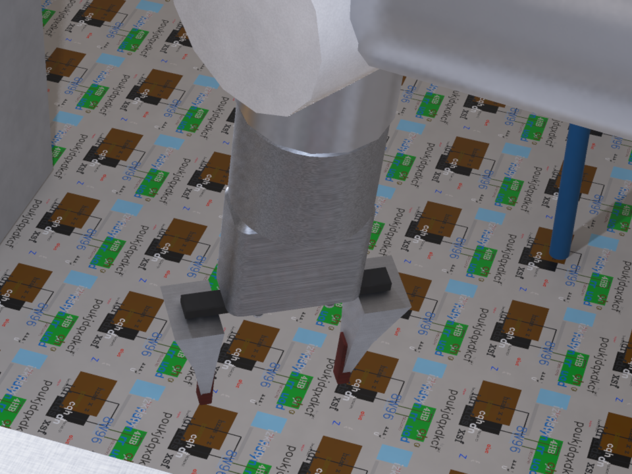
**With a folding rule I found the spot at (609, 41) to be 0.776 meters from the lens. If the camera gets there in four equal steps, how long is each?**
0.194 meters

